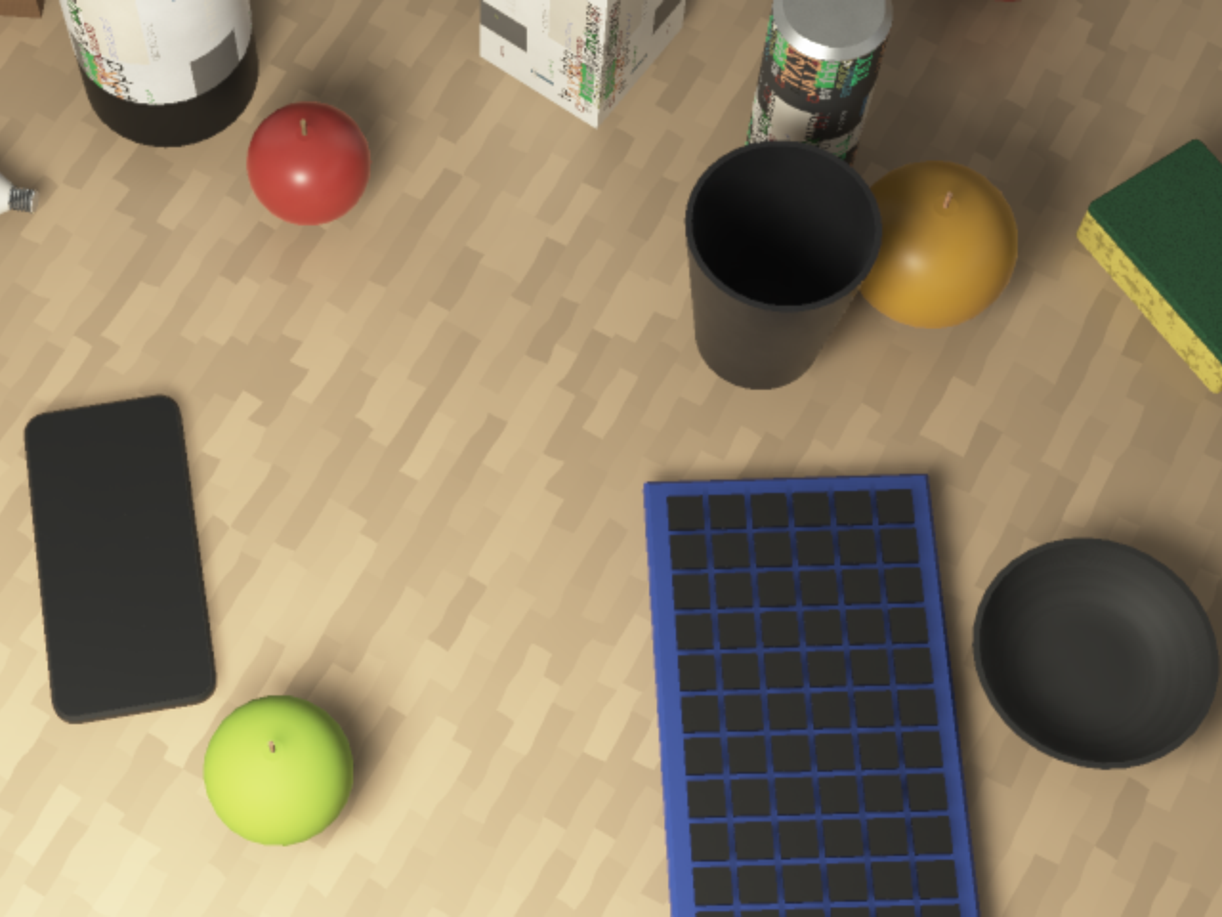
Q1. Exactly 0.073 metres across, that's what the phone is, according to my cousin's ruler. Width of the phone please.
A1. 0.073 metres

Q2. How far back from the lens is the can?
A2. 1.039 metres

